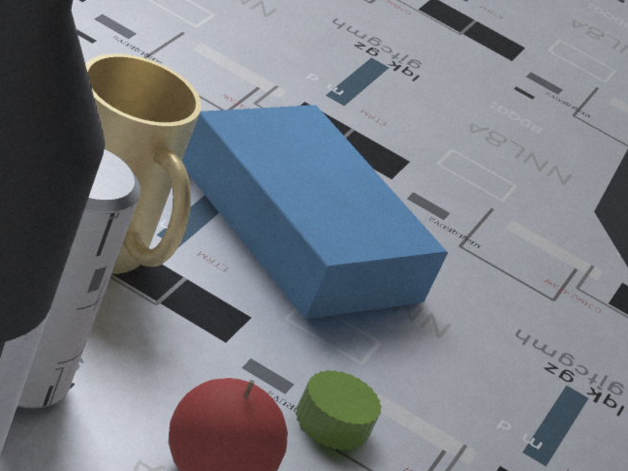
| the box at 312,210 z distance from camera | 111.4 centimeters |
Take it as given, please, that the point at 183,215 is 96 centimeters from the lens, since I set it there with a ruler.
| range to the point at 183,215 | 96 centimeters |
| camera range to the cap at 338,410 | 95.5 centimeters |
